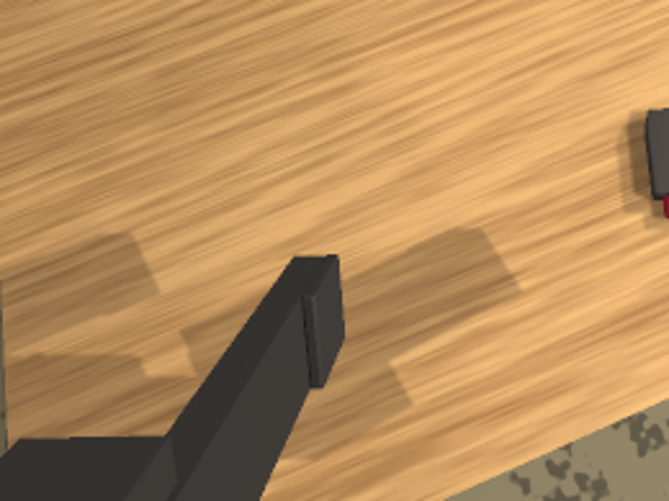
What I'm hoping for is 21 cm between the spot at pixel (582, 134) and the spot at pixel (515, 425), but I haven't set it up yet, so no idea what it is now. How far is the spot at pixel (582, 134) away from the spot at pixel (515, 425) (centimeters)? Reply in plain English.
From the spot at pixel (582, 134) to the spot at pixel (515, 425) it is 9.3 cm.
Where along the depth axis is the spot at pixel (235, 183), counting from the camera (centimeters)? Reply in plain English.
The z-distance from the camera to the spot at pixel (235, 183) is 25.5 cm.
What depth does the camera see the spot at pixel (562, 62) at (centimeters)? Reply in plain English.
Measured from the camera, the spot at pixel (562, 62) is 23 cm away.
